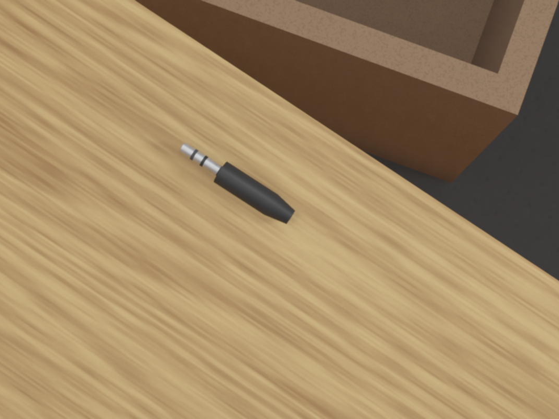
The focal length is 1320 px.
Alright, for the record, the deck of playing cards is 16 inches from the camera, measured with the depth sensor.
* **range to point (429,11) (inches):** 27.6
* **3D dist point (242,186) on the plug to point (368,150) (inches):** 12.1
